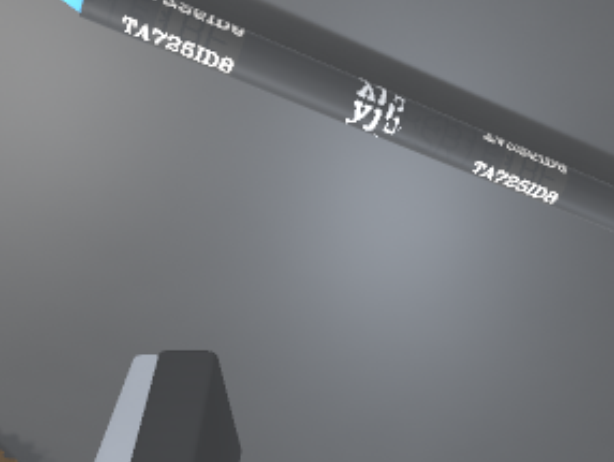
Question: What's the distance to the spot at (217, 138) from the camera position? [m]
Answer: Maybe 0.187m.

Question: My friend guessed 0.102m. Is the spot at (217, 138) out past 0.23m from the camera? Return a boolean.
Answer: false

